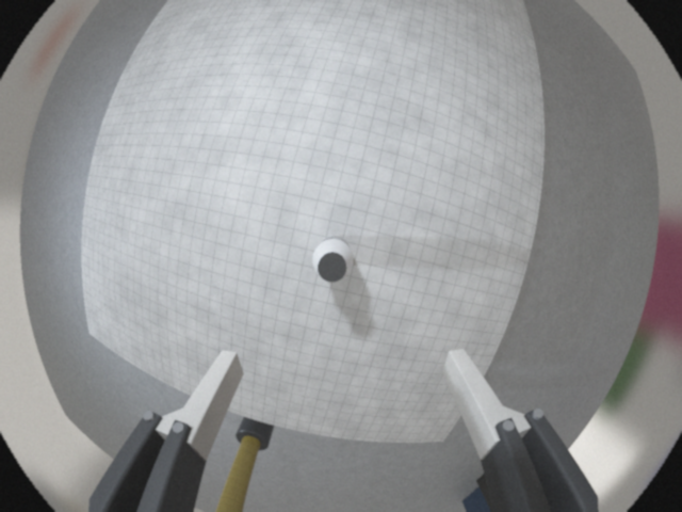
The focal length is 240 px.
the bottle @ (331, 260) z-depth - 24.2 cm
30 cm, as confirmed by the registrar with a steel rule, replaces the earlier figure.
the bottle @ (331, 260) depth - 30 cm
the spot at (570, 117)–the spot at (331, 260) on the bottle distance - 276.3 cm
